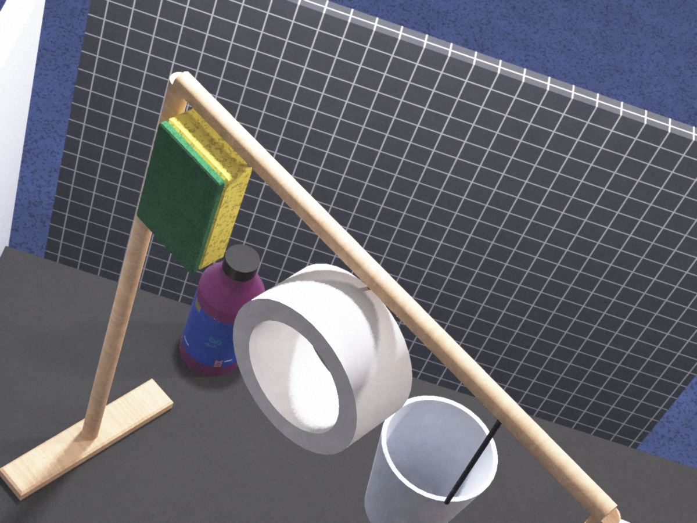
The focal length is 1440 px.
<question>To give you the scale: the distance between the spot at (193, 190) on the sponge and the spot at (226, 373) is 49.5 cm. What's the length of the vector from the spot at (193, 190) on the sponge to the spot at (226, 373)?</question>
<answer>49.5 cm</answer>
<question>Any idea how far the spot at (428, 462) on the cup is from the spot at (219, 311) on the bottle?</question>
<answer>36.1 cm</answer>
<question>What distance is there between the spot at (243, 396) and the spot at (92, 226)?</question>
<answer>55.9 cm</answer>
